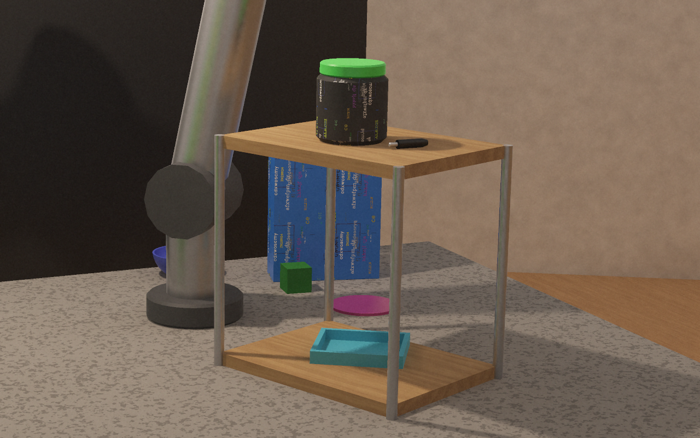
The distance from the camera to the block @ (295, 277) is 226 centimetres.
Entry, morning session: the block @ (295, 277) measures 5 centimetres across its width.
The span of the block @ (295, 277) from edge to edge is 5 centimetres.
